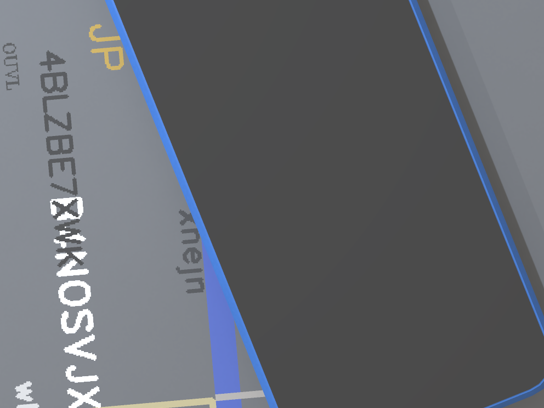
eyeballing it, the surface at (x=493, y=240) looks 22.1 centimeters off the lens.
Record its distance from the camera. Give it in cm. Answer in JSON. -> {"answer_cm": 30.6}
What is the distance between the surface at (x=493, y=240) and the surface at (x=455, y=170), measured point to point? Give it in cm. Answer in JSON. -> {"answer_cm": 1.9}
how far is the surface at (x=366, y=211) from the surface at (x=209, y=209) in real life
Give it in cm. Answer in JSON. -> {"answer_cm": 3.7}
